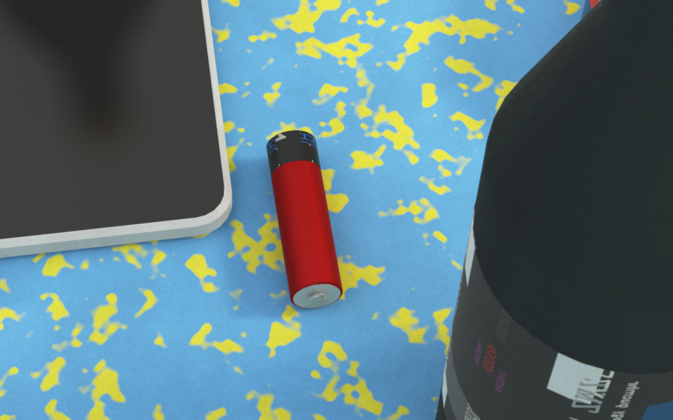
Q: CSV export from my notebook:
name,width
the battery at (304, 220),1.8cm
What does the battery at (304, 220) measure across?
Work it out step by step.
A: Real span ≈ 1.8 cm (your figure)
So the width is 1.8 cm.
